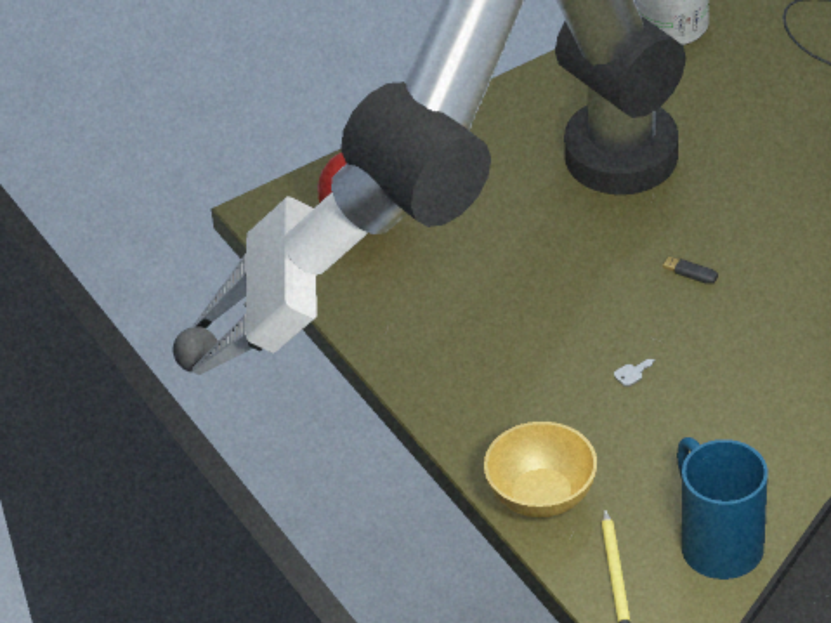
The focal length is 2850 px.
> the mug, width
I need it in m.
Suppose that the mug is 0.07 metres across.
0.07
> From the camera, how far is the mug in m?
2.38
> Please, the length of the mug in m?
0.12
